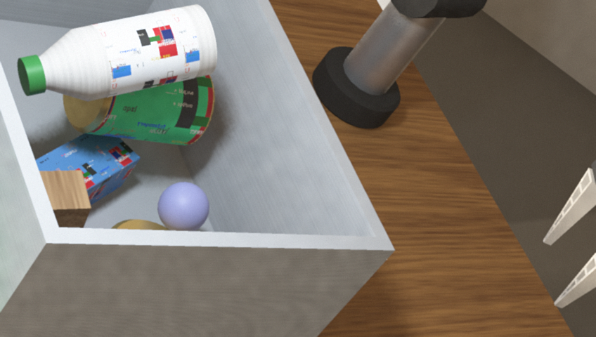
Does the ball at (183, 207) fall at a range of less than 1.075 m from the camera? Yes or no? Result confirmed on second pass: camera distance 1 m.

Yes.

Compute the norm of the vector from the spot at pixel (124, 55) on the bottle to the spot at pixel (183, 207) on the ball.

0.124 m

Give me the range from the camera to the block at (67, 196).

0.934 m.

